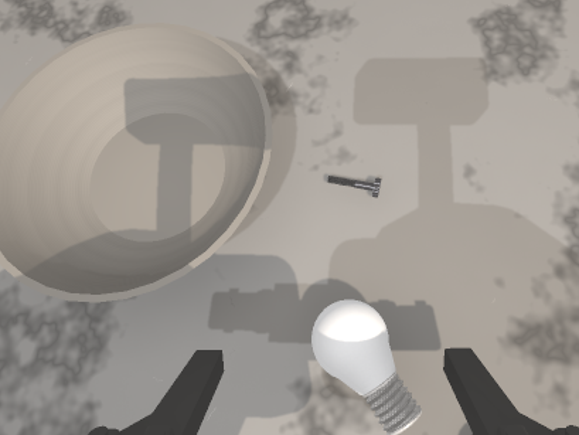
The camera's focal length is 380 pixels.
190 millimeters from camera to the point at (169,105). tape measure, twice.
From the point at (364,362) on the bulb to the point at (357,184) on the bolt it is 72 millimeters.
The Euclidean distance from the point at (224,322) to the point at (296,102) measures 107 millimeters.
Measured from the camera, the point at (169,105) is 190 millimeters away.
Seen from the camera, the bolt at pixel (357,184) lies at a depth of 161 millimeters.
